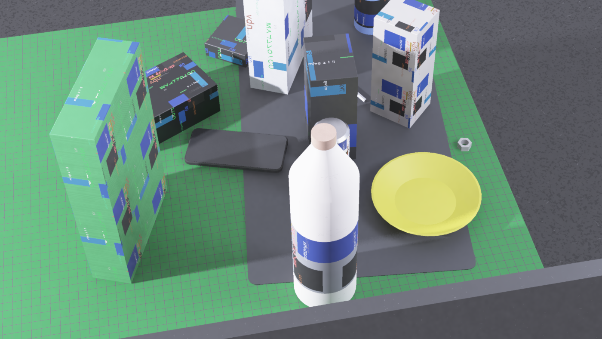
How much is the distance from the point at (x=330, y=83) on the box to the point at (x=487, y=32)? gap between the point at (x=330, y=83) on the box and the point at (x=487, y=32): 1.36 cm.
Roughly 1.36 m. The 1.36 cm figure must have the wrong number or unit.
